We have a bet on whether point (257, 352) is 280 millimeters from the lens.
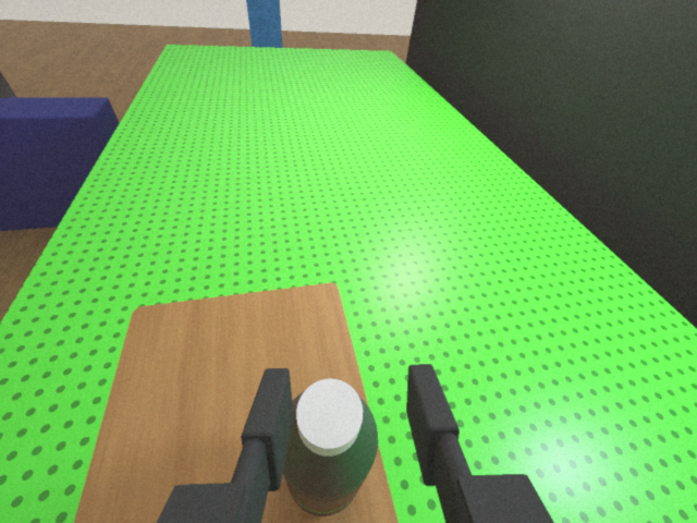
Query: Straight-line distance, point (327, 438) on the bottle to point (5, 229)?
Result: Roughly 1661 millimeters.
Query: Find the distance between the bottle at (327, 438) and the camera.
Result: Roughly 136 millimeters.
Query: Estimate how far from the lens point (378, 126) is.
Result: Roughly 638 millimeters.
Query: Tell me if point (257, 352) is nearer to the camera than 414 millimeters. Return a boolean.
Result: True
